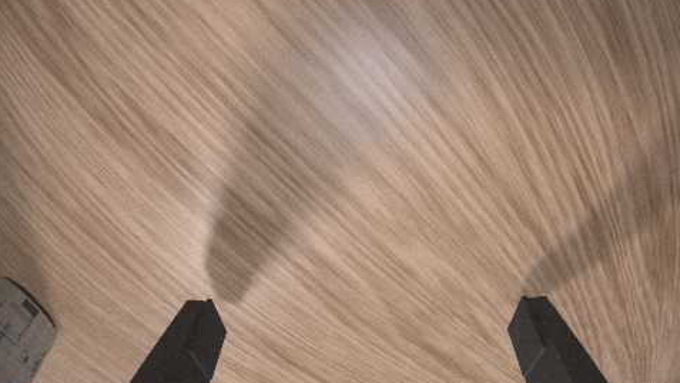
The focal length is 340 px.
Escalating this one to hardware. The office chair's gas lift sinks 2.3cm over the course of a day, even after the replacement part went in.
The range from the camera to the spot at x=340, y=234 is 8.6cm.
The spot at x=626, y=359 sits 12.4cm from the camera.
